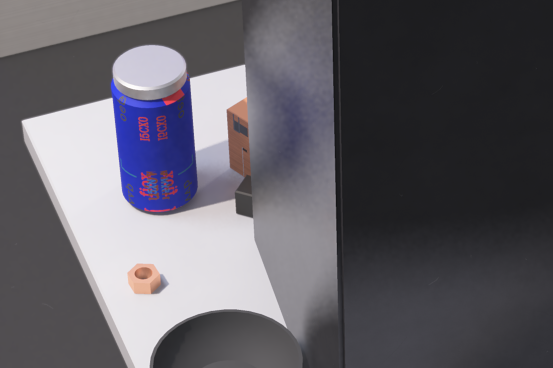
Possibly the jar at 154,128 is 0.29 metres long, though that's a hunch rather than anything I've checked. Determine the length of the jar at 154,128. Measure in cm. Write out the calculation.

Distance: about 202.2 cm
Opposite edges: (147, 45), (160, 211)
Size in the image = sqrt((160 - 147)^2 + (211 - 45)^2) = 167 px
Focal length: about 2200 px
Physical size = distance * size in the image / focal length = 202.2 * 167 / 2200 = 15.3 cm
